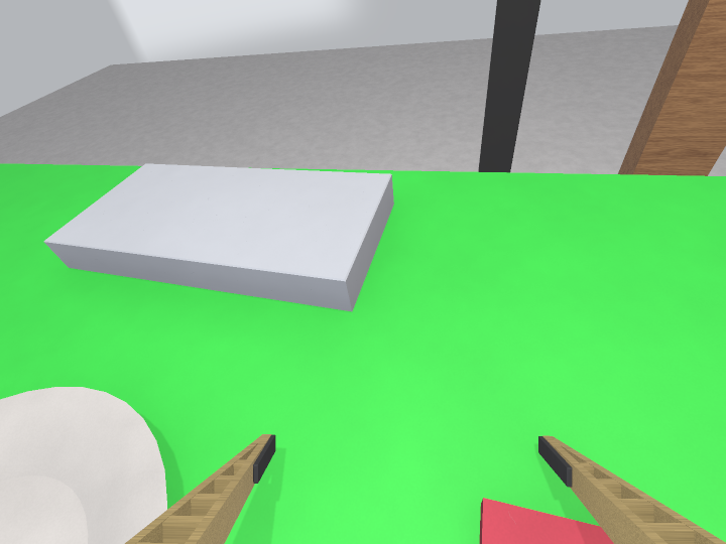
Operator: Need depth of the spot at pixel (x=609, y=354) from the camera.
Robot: 179 millimeters
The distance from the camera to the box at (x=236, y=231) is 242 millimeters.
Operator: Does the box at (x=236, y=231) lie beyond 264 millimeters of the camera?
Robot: nope
